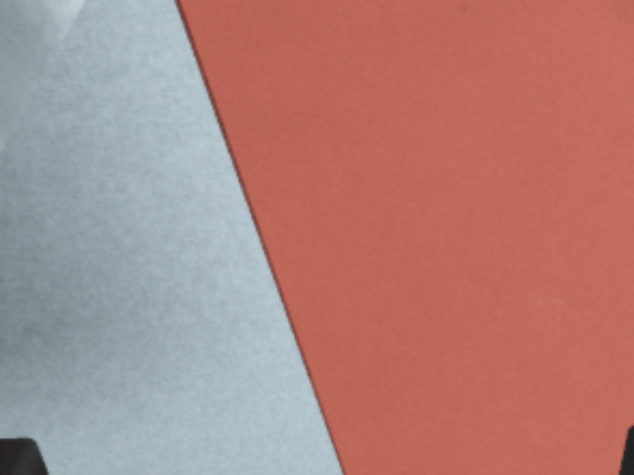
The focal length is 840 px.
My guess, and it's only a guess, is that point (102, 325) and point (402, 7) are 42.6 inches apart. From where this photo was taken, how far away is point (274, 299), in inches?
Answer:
45.5
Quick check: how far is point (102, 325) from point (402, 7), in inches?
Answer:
40.9
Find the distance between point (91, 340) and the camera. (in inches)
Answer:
47.8
